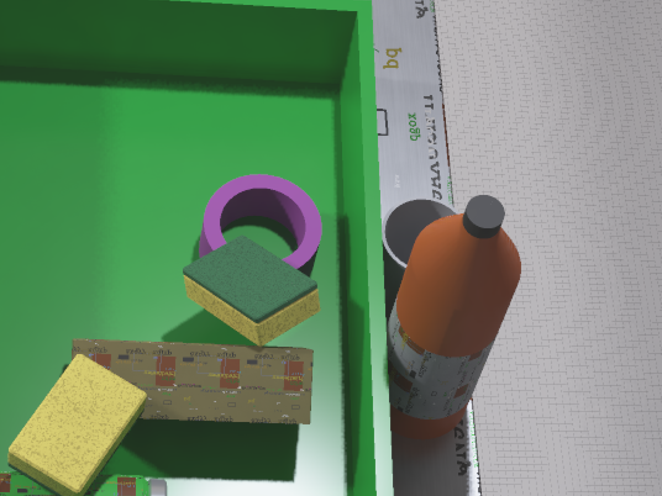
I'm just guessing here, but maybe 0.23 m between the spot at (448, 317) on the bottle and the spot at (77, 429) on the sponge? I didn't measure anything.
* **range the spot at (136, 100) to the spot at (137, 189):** 0.1 m
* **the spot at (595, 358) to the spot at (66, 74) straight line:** 1.04 m
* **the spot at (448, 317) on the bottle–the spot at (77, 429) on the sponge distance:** 0.31 m
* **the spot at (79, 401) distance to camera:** 1.82 m
